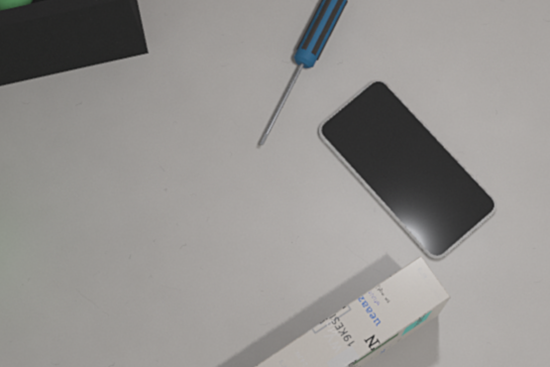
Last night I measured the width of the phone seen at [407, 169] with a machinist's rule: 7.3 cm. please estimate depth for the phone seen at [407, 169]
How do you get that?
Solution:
True size ≈ 7.3 cm (from the question)
Endpoints: (374, 198), (438, 140)
Size in the image = √((438 - 374)² + (198 - 140)²) = 86 px
Focal length ≈ 1210 px
Depth = focal length × true size / size in the image = 1210 × 7.3 / 86 = 102.7 cm
